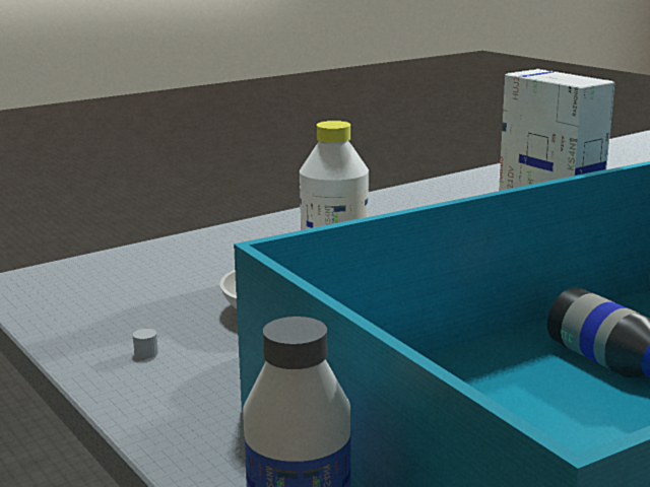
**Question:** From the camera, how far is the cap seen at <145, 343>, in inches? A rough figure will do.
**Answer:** 28 in

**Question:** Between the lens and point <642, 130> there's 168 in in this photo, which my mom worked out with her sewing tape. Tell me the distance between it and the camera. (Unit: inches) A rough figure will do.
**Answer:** 168 in

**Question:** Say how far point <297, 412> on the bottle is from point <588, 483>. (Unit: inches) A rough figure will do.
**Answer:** 5 in

